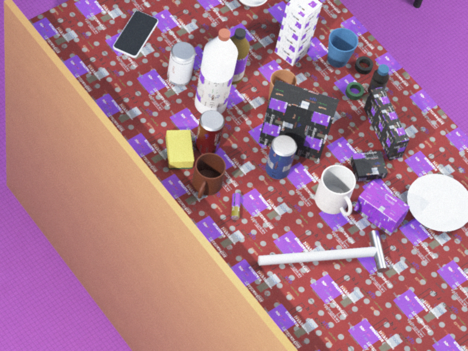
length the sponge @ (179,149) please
approx. 0.11m
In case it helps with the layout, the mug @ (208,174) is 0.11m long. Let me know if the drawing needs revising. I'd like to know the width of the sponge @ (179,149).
approx. 0.07m
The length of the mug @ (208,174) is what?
0.11m
